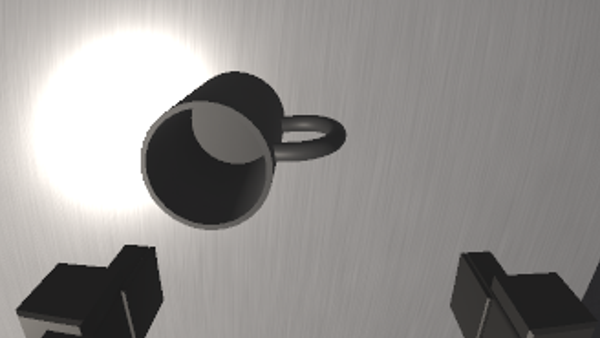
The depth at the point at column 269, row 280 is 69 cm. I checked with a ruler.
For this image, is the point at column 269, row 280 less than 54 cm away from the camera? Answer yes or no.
no
